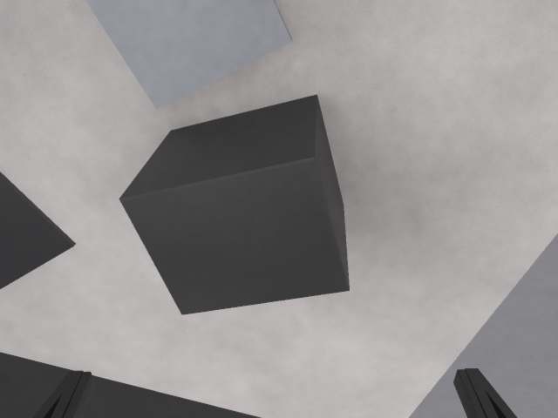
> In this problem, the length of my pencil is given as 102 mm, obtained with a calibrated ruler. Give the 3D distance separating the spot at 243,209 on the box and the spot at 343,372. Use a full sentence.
Taking depth into account, the spot at 243,209 on the box and the spot at 343,372 are 200 mm apart.
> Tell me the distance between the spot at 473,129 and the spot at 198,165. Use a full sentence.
The segment joining the spot at 473,129 and the spot at 198,165 has a length of 133 mm.
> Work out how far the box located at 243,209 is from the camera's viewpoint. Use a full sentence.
The camera depth at the box located at 243,209 is 165 mm.
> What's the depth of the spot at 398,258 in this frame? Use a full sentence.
Measured from the camera, the spot at 398,258 is 257 mm away.
